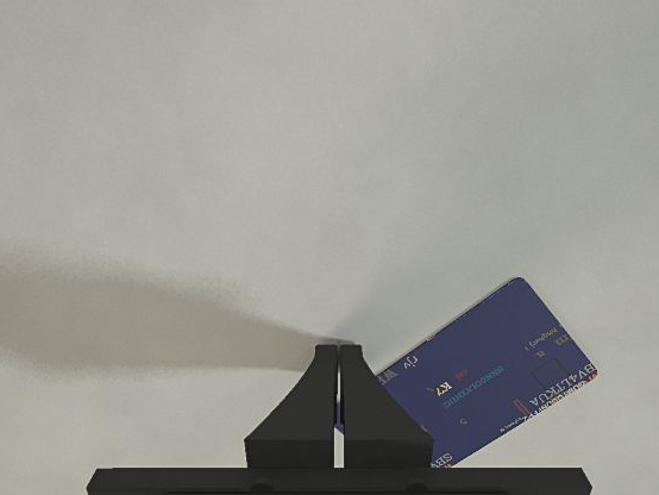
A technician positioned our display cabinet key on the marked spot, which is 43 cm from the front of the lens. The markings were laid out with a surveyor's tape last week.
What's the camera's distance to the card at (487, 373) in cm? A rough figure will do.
16 cm.
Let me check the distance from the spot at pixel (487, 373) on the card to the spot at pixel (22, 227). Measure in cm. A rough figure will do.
16 cm.
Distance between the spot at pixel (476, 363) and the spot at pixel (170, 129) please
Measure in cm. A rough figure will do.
12 cm.
